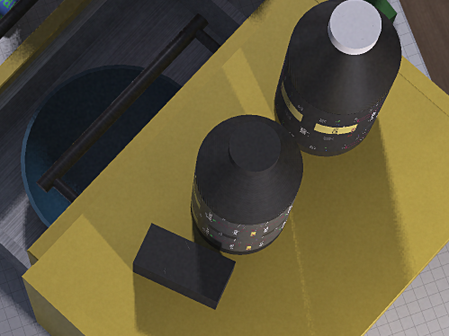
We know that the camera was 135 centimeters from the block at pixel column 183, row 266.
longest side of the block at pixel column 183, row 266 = 6 centimeters
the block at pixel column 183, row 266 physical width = 3 centimeters
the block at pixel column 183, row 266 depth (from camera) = 135 centimeters
